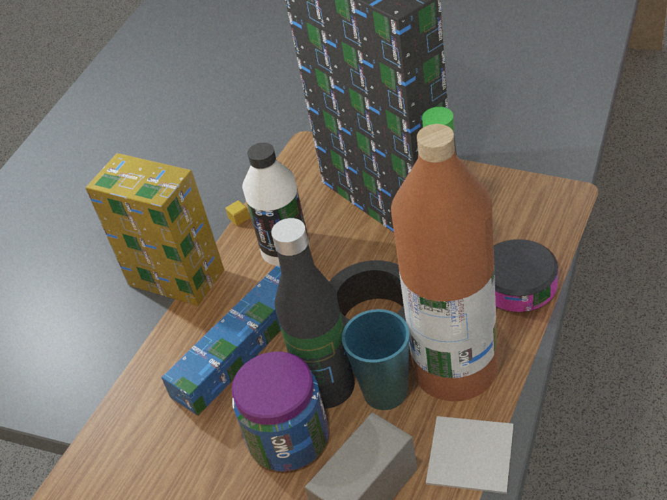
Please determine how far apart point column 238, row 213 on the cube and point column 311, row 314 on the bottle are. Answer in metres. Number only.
0.336
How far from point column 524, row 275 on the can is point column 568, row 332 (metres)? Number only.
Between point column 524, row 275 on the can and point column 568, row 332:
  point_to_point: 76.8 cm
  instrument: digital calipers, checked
0.768
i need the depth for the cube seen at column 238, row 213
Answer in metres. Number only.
1.102
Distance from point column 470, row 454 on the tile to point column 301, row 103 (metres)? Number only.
0.587
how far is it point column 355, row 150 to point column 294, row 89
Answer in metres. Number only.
0.293
